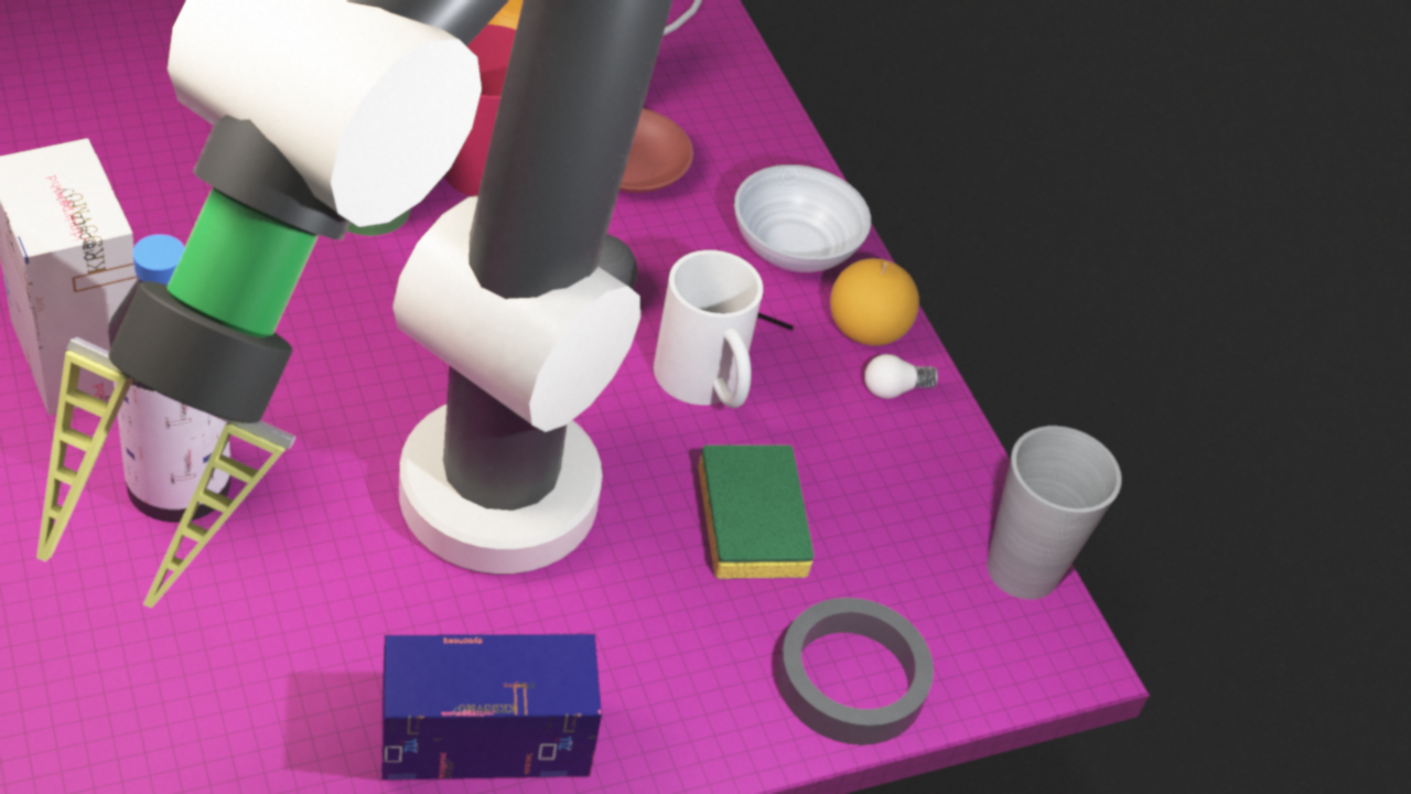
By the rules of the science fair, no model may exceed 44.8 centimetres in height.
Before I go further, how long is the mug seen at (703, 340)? Looks like 11.2 centimetres.
